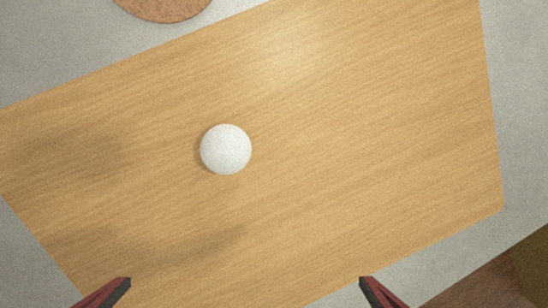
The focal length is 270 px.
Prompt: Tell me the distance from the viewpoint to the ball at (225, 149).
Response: 20.7 centimetres

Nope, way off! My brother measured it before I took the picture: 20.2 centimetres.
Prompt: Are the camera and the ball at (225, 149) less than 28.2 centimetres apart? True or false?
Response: True

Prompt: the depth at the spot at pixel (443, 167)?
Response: 29.1 centimetres

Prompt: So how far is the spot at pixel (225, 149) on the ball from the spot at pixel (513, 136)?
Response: 31.6 centimetres

